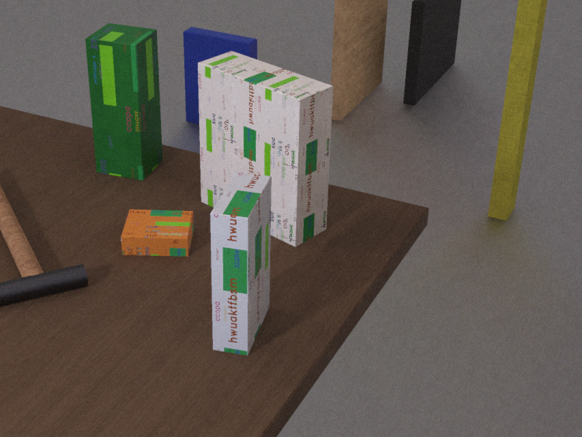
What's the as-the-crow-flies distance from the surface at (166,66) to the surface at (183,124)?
0.619 meters

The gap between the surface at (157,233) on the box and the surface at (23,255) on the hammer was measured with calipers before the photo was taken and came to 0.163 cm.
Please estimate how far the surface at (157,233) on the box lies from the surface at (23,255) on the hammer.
About 0.163 meters, going by the photo. Is 0.163 cm a typo?

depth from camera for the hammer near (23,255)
1.156 meters

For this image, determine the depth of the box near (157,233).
1.205 meters

